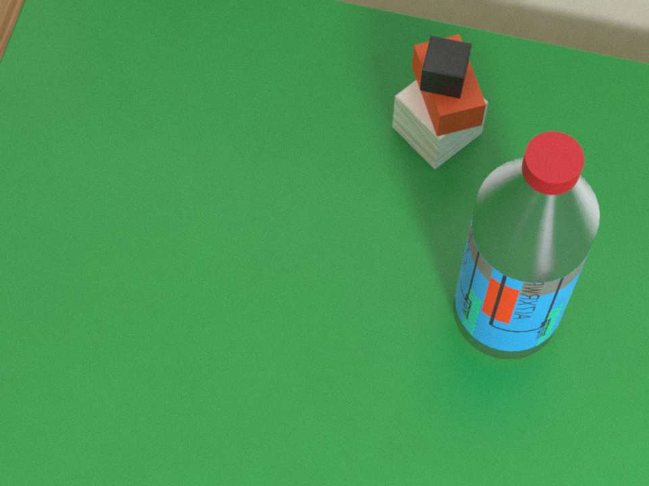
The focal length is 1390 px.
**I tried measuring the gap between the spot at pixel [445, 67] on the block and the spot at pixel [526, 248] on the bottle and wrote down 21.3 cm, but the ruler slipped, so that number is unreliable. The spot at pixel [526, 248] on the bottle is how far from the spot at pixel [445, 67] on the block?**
Roughly 16.4 cm in a straight line.

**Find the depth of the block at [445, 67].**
Maybe 85.4 cm.

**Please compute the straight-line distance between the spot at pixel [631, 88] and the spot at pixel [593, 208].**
Roughly 23.7 cm in a straight line.

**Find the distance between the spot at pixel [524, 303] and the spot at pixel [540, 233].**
Straight line: 7.2 cm.

